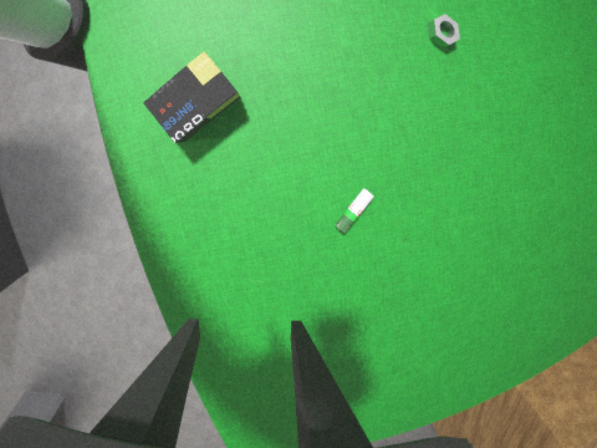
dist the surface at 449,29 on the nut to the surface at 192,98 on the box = 29.3 cm
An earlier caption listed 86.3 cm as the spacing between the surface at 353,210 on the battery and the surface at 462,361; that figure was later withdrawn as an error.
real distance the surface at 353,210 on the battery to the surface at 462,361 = 33.2 cm
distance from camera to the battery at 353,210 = 33.9 cm
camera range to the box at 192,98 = 25.8 cm
